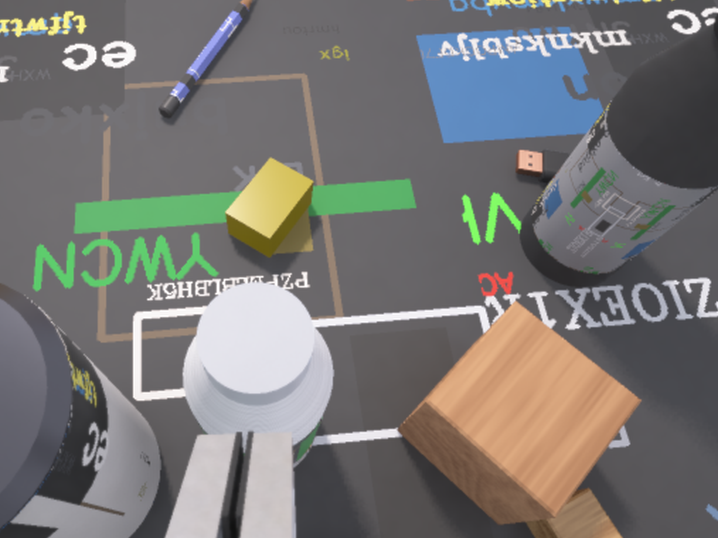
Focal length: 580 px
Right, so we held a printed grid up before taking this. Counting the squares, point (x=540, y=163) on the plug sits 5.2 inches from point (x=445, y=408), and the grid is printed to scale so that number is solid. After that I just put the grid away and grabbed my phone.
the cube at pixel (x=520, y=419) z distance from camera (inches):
6.5
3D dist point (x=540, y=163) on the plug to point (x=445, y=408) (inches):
5.2
